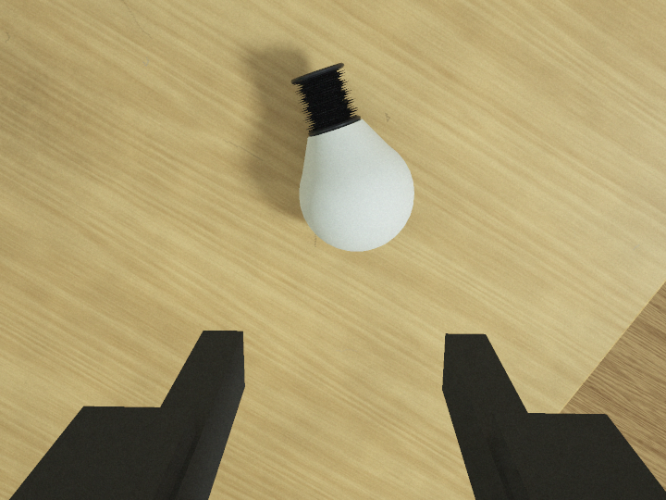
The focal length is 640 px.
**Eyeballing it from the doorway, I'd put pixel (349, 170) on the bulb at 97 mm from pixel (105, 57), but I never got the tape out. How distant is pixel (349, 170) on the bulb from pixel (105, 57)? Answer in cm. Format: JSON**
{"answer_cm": 13.8}

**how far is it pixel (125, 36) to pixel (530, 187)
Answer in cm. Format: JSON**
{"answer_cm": 21.2}

